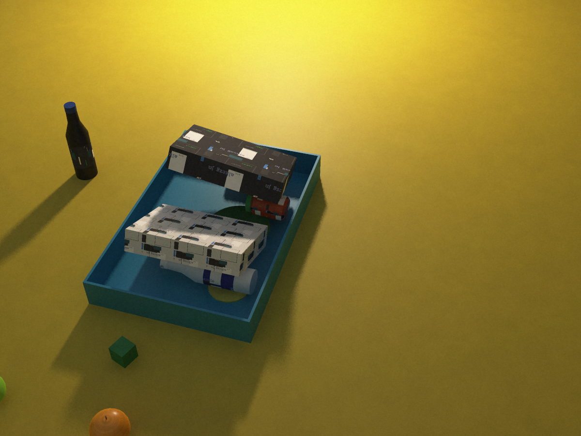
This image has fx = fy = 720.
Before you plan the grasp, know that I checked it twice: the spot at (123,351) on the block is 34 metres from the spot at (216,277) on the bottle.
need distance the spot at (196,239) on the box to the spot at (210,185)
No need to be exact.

About 0.4 metres, straight-line.

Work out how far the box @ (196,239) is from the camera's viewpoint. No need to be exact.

1.6 metres.

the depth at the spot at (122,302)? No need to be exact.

Looks like 1.6 metres.

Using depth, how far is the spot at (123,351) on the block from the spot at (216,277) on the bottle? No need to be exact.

About 0.3 metres, going by the photo. Is 34 metres a typo?

